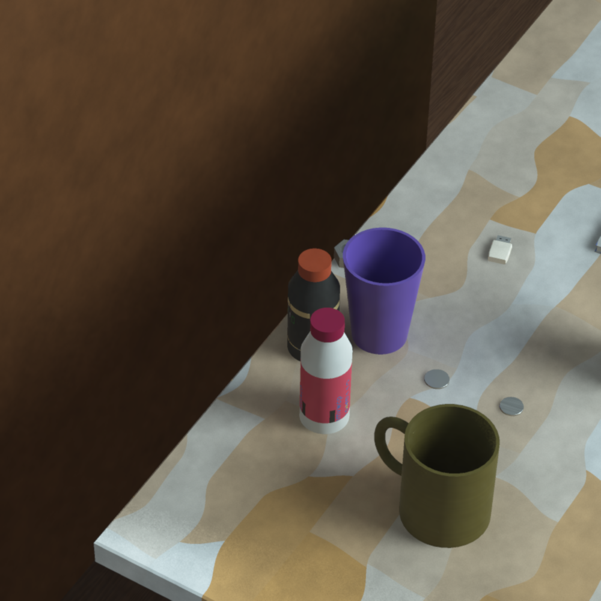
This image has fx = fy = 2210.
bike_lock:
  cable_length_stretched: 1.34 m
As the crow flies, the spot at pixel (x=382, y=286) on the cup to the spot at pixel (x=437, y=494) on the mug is 0.22 m.
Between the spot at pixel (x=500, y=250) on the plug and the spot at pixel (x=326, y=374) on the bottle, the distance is 0.3 m.
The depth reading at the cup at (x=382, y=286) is 1.99 m.
